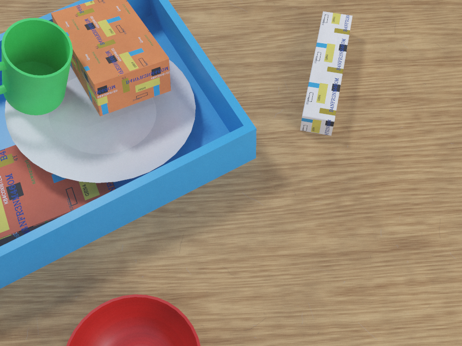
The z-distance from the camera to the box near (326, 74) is 82 centimetres.
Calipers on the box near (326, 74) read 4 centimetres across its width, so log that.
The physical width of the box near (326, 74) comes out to 4 centimetres.
